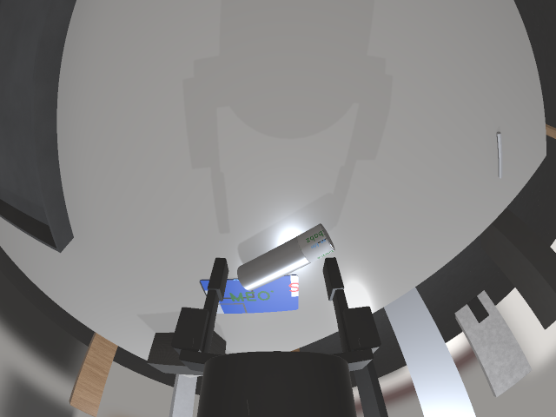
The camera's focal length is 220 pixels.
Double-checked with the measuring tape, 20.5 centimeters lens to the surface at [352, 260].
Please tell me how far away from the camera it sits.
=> 20.5 centimeters
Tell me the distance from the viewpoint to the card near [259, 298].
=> 22.7 centimeters
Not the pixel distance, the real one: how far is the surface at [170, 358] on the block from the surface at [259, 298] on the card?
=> 17.3 centimeters
